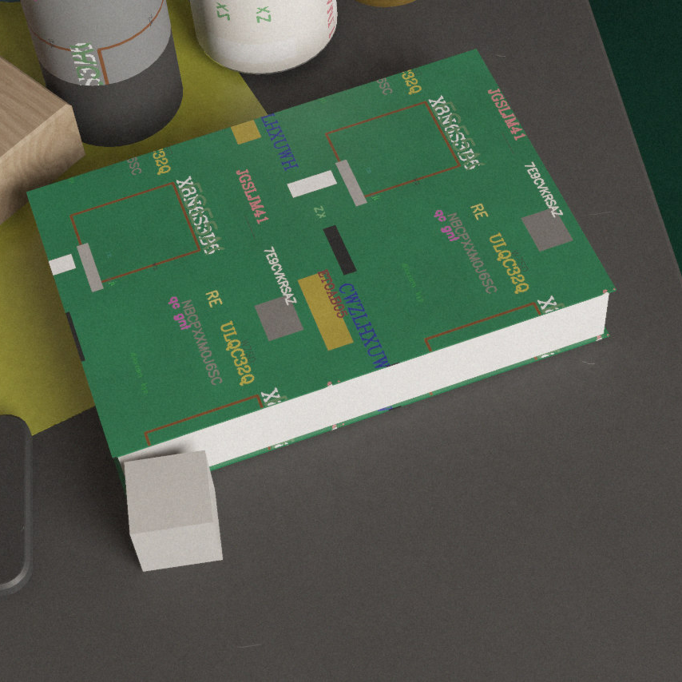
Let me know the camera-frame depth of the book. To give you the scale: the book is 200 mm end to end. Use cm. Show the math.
True span = 20.0 cm (your figure)
Opposite edges: (76, 345), (556, 186)
Span in pixels = √((556 − 76)² + (345 − 186)²) = 506 px
Focal length ≈ 1620 px
Distance from the camera = focal length × true span ÷ span in pixels = 1620 × 20.0 ÷ 506 = 64.0 cm
